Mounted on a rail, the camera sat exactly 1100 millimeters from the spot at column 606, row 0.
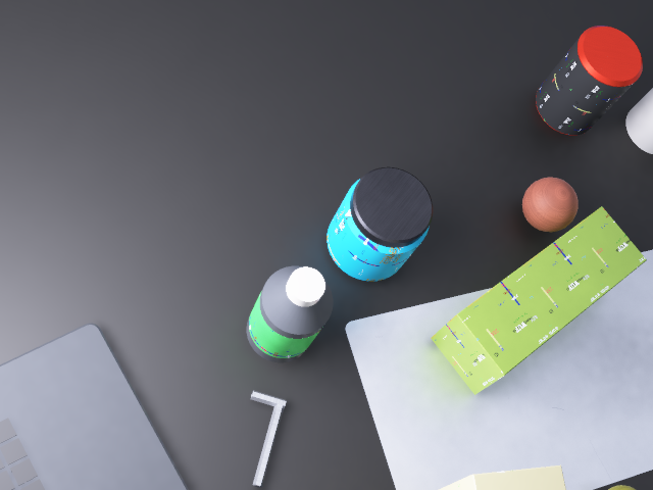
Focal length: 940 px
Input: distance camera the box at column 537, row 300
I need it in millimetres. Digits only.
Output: 840
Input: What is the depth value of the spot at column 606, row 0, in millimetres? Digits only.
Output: 1100
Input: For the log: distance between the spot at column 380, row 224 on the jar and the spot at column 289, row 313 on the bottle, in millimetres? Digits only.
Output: 119
